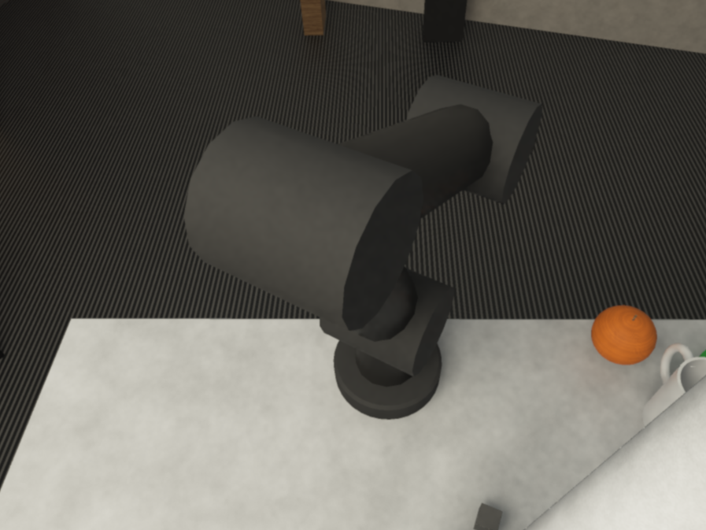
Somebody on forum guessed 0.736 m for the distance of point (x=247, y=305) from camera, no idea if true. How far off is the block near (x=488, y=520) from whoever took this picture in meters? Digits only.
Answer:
0.564
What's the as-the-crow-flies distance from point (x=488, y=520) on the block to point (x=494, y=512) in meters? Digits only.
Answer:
0.011
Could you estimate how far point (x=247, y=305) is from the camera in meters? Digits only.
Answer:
1.924
